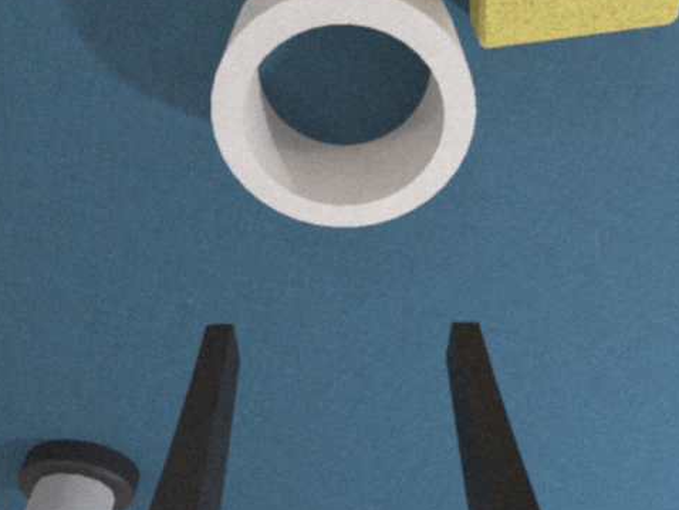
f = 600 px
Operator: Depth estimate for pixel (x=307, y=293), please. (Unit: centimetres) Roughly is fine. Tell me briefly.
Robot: Close to 35 centimeters.
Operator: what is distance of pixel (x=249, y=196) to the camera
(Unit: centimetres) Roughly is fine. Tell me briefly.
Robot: Approximately 31 centimeters.
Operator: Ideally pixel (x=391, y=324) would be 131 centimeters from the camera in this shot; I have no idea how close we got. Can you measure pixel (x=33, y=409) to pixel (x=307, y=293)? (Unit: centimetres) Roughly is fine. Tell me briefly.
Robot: ~24 centimeters
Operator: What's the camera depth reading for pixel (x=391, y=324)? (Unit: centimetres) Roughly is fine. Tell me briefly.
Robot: Pixel (x=391, y=324) sits about 37 centimeters away.
